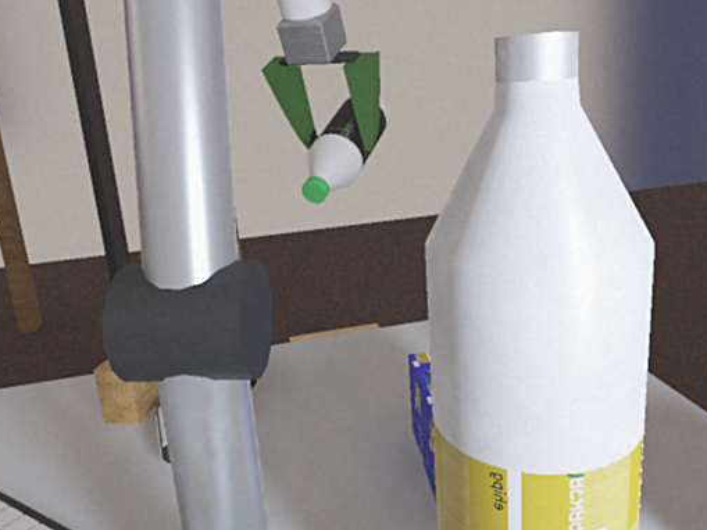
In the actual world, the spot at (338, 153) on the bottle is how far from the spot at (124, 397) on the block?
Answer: 34.4 centimetres
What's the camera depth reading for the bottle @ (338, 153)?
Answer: 73.3 centimetres
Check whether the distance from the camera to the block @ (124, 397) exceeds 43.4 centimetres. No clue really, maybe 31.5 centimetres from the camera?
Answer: yep
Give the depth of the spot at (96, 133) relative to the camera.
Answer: 240.1 centimetres
